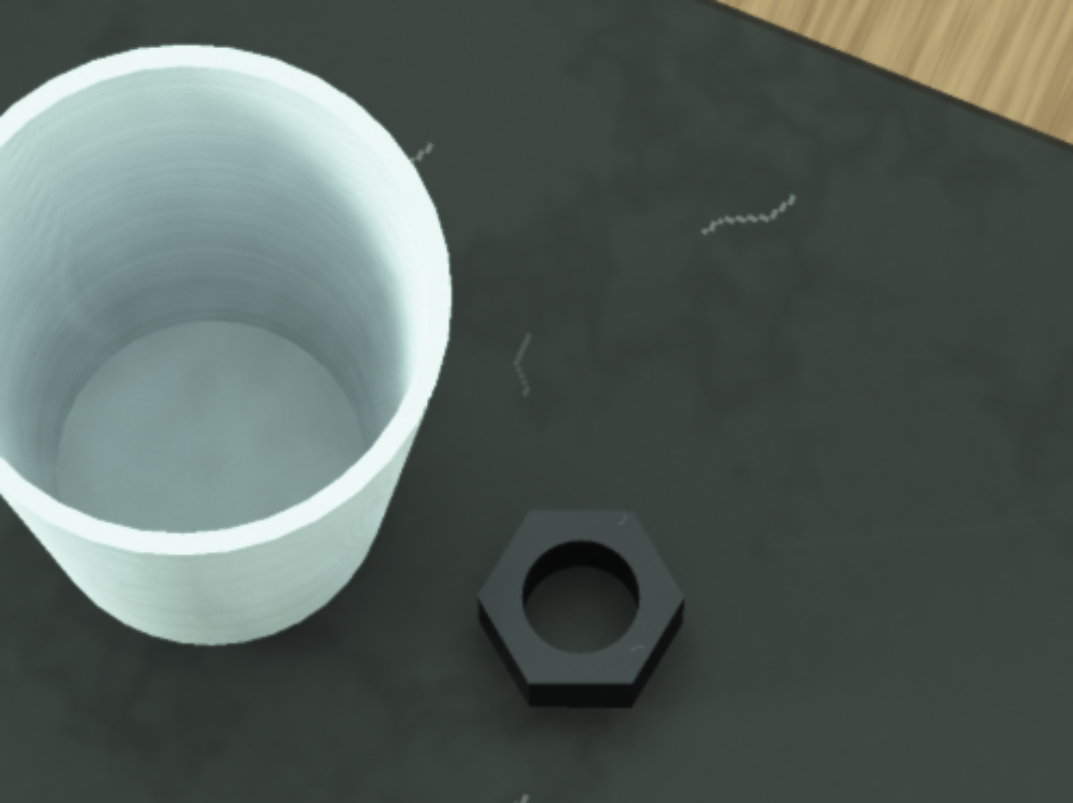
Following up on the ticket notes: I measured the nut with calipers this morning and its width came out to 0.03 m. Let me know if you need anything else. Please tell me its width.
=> 0.03 m
